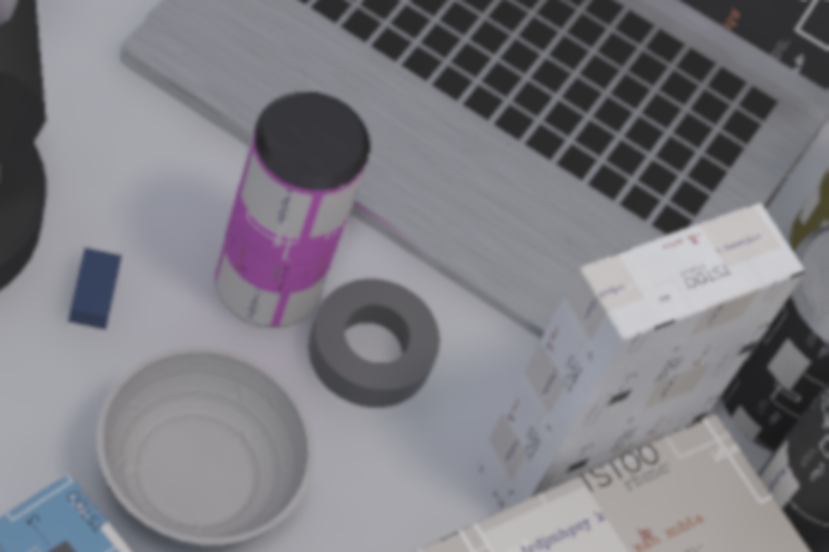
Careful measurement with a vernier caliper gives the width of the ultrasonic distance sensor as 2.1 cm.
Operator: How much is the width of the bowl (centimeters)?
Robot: 10 cm
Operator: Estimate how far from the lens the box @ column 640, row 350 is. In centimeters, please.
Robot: 100.8 cm
